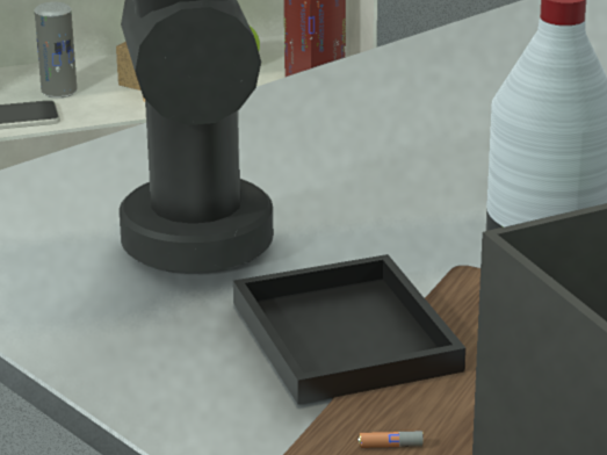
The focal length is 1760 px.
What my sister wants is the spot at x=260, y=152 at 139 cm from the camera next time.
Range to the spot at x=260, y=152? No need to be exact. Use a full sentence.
The scene depth at the spot at x=260, y=152 is 168 cm.
